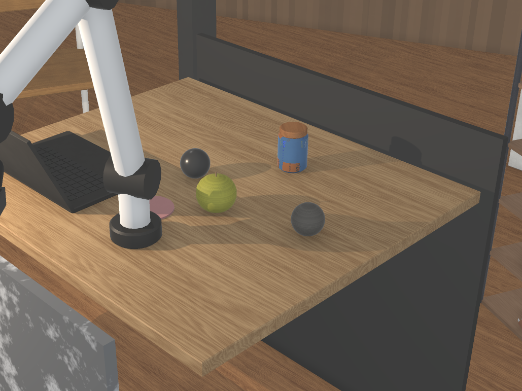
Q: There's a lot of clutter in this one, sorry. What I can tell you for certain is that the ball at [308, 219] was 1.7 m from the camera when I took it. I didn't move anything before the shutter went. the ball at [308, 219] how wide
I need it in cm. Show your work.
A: Depth ≈ 170.0 cm (from the question)
Edge pixels: (290, 219), (324, 219)
Size in pixels = 324 - 290 = 34 px
Focal length ≈ 880 px
True size = depth · size in pixels / focal length = 170.0 · 34 / 880 = 6.6 cm
